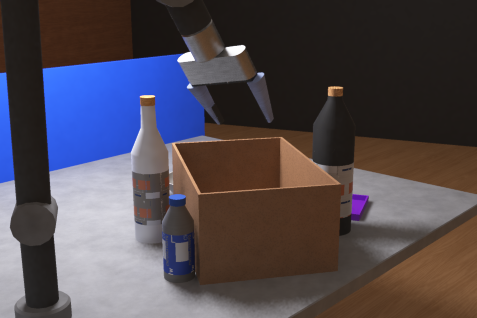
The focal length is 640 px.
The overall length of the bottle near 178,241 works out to 159 millimeters.
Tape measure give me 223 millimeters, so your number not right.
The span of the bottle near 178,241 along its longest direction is 223 millimeters.
